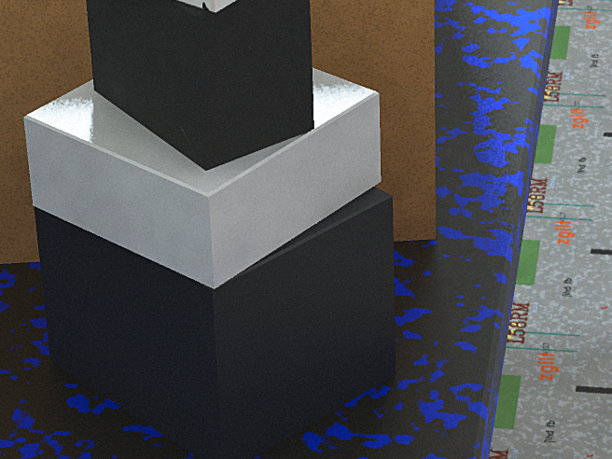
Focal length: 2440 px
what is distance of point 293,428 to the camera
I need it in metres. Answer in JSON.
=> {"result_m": 0.827}
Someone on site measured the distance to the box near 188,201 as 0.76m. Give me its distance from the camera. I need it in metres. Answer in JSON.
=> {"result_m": 0.76}
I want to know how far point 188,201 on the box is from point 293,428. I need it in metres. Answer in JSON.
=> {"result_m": 0.107}
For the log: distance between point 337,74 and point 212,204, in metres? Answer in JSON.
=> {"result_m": 0.151}
